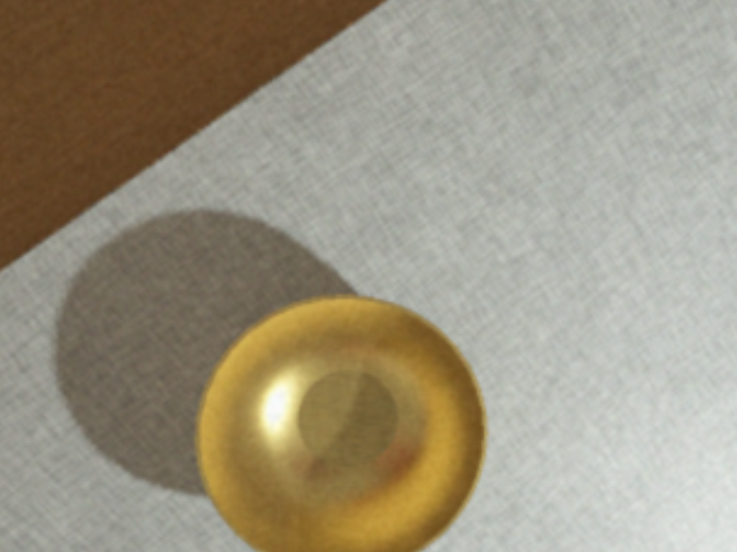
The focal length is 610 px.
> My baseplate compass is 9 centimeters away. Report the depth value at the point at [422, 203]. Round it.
46 centimeters
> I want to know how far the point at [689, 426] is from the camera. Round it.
46 centimeters
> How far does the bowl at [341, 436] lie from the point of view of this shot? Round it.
45 centimeters
